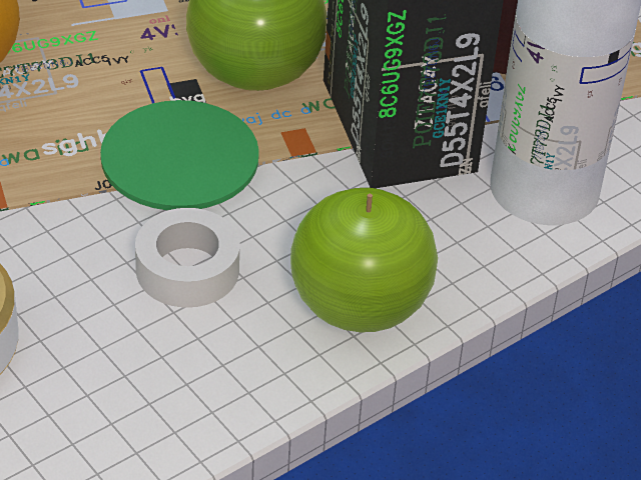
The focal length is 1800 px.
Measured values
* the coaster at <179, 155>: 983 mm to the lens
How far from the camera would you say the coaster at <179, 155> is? 983 mm.
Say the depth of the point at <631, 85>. 1051 mm.
